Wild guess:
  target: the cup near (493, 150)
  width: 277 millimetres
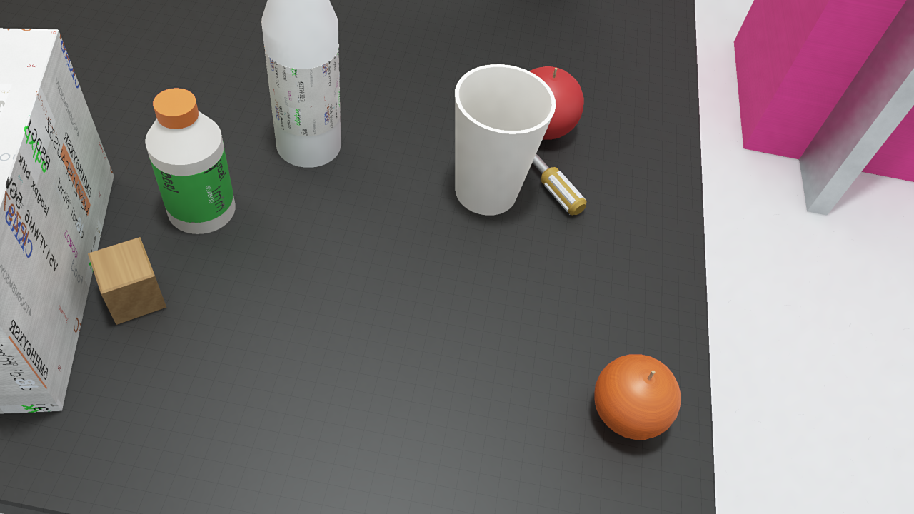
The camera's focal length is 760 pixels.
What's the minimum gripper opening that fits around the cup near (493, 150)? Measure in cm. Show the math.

Depth ≈ 61.3 cm
Edges: (455, 139), (541, 139)
Span in pixels = 541 - 455 = 86 px
Real span = depth · span in pixels / focal length = 61.3 · 86 / 760 = 6.9 cm
